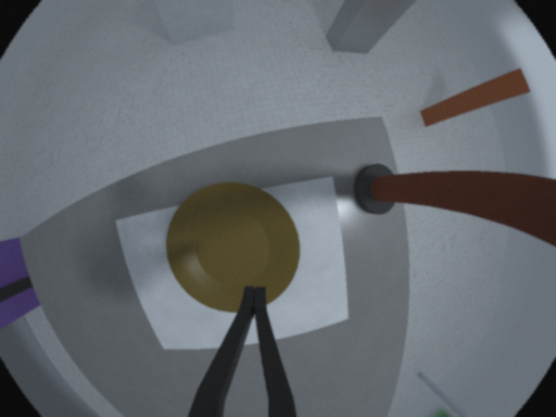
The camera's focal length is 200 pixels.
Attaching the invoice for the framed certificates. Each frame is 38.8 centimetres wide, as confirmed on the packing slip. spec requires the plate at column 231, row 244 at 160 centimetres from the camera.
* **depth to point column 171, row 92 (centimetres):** 111.2
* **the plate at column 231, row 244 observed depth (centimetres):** 29.5
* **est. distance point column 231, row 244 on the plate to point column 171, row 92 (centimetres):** 141.3
